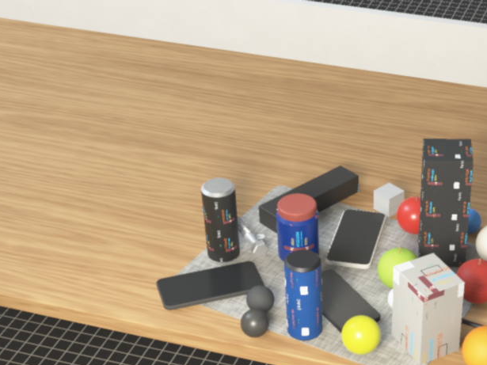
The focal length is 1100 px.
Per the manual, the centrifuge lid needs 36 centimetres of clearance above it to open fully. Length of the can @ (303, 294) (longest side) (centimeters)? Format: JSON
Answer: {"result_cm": 14}
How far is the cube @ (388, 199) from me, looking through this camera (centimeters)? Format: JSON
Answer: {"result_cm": 186}
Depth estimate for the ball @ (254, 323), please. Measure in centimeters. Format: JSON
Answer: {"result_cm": 161}
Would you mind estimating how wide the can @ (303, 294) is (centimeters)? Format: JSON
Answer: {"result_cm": 5}
